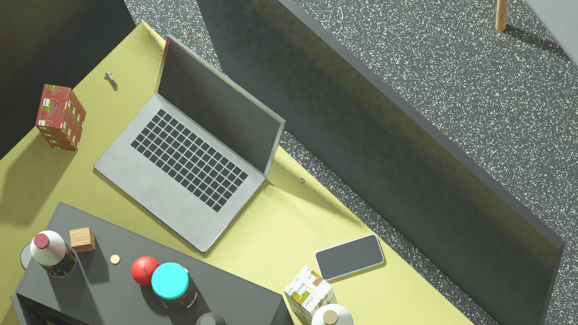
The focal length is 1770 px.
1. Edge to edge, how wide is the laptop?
0.34 meters
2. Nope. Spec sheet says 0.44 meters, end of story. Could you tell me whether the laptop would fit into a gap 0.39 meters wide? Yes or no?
no
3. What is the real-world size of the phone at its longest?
0.19 meters
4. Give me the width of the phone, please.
0.09 meters
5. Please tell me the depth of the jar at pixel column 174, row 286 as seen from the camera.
4.64 meters
